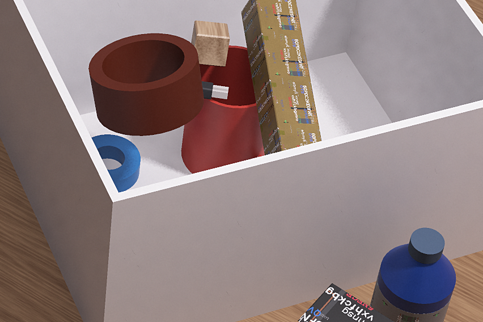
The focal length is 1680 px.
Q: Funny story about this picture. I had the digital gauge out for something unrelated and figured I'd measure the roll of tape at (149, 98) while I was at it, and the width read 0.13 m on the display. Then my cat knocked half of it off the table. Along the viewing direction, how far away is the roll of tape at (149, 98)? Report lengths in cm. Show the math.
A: Actual size ≈ 13.0 cm (given)
Edges: (93, 93), (200, 75)
Apparent size = √((200 - 93)² + (93 - 75)²) = 109 px
Distance = focal length · actual size / apparent size = 1680 · 13.0 / 109 = 200.4 cm
